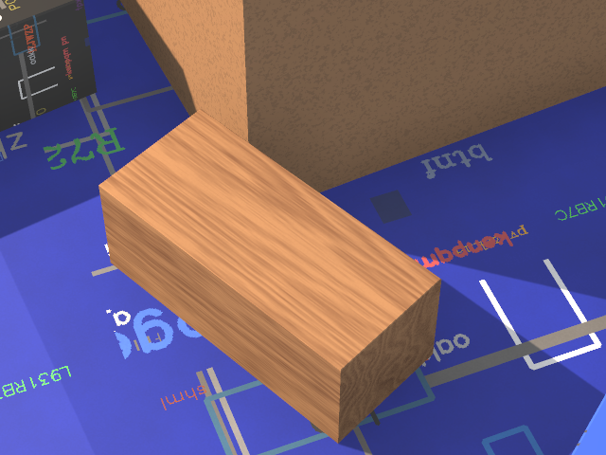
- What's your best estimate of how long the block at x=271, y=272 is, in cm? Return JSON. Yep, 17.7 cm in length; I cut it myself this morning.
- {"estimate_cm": 17.7}
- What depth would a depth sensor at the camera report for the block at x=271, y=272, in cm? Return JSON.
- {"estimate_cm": 74.6}
